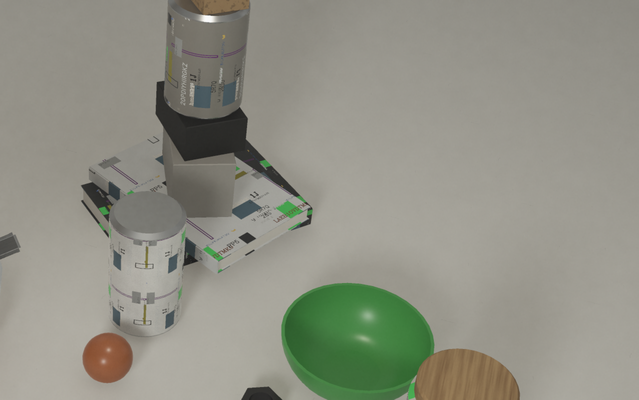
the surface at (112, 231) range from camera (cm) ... 97.8
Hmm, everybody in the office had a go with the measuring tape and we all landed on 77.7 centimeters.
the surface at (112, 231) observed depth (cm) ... 77.7
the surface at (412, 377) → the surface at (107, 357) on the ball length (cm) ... 20.9
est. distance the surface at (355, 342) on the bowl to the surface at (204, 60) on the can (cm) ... 23.1
